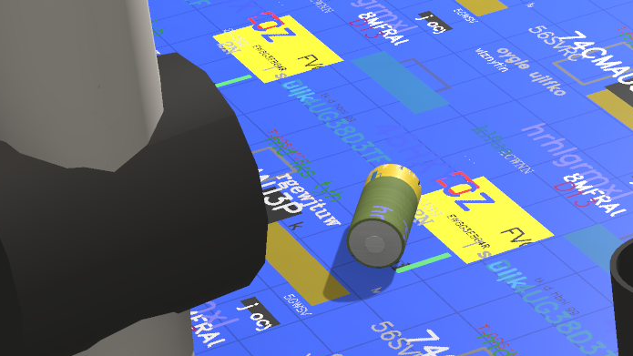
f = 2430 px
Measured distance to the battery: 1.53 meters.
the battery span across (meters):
0.04
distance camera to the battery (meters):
1.53
